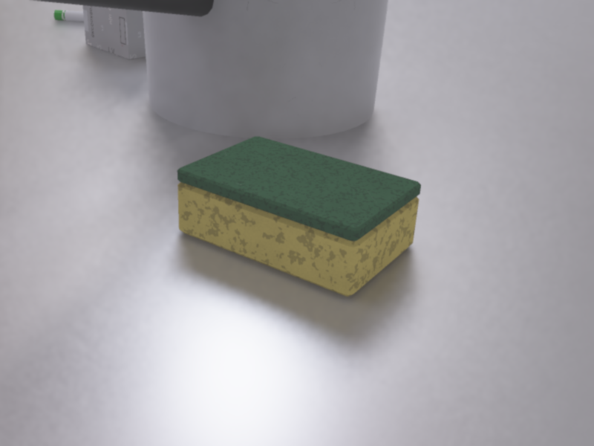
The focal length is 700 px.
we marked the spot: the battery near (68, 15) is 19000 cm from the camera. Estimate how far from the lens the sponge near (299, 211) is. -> around 28 cm
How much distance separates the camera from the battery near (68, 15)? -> I think there's been a mix-up: it looks like 73.4 cm, not 19000 cm.
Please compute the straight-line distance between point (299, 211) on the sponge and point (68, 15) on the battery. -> around 55.6 cm
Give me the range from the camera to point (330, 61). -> around 43.4 cm
